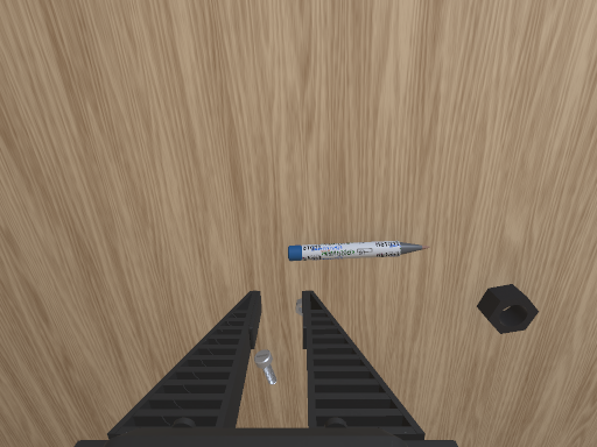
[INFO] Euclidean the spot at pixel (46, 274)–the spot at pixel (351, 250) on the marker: 246 millimetres
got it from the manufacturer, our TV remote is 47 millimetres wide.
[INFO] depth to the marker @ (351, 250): 213 millimetres
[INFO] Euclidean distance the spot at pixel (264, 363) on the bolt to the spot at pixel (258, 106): 204 millimetres
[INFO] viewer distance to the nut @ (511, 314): 237 millimetres
